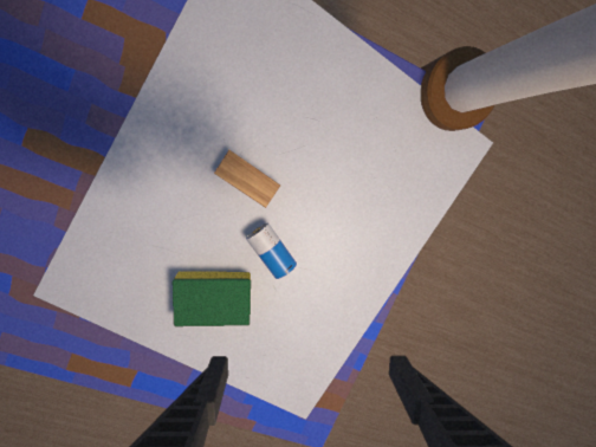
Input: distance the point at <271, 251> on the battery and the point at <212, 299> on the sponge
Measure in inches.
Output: About 3.5 in
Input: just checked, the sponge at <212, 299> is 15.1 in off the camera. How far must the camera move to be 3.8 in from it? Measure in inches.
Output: 11.3 in
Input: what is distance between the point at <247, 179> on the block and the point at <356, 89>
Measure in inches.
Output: About 6.5 in
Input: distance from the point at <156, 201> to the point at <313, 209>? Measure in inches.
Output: About 7.4 in
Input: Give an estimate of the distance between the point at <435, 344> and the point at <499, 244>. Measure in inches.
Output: About 17.4 in
